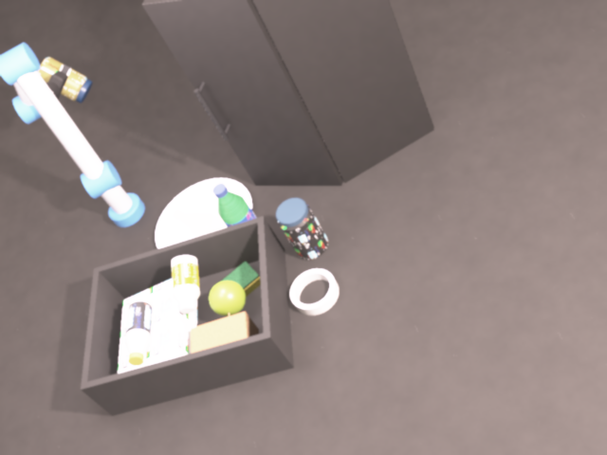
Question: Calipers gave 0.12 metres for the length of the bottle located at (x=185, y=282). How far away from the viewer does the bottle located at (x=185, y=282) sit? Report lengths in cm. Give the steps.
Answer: Physical size ~ 12.0 cm (as stated)
Edges: (184, 256), (187, 312)
Size in the image = sqrt((187 - 184)**2 + (312 - 256)**2) = 56 px
Focal length ~ 850 px
Distance from the camera = focal length * physical size / size in the image = 850 * 12.0 / 56 = 182.1 cm
